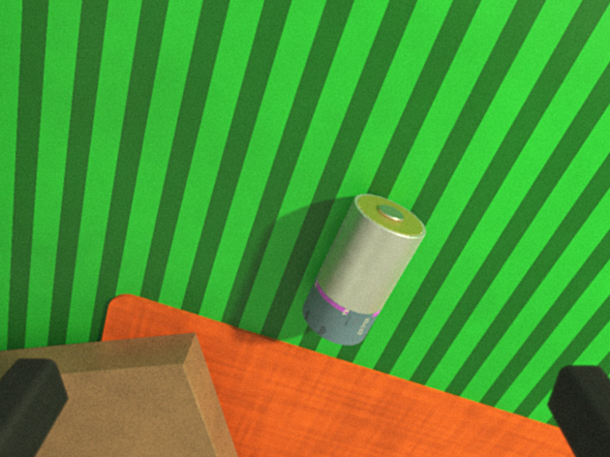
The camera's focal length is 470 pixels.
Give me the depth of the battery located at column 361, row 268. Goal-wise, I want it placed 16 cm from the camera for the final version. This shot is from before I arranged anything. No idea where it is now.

19.1 cm.

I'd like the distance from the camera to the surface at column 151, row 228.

22.3 cm.

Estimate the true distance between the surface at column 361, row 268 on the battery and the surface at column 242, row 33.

10.4 cm.

